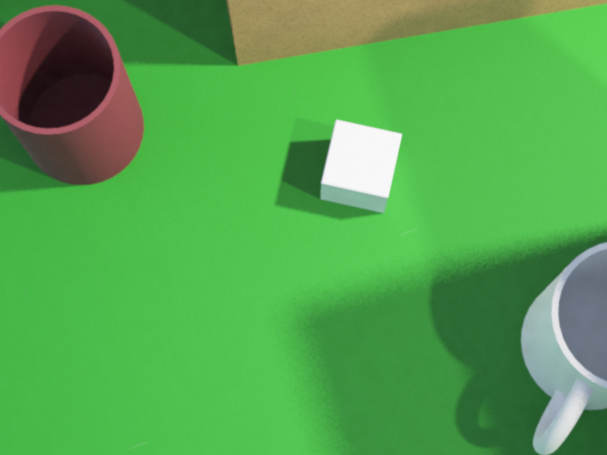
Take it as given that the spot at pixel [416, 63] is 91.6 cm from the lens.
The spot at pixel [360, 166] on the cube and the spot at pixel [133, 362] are 19.8 cm apart.
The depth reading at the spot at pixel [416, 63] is 91.6 cm.
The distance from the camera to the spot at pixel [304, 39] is 88.8 cm.
